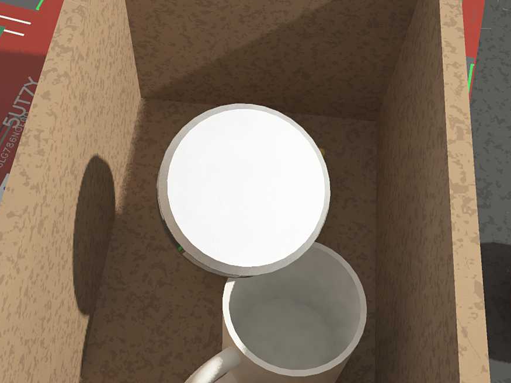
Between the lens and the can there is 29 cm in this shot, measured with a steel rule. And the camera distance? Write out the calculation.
Depth = 29.0 cm (as stated)
Answer: 29.0 cm
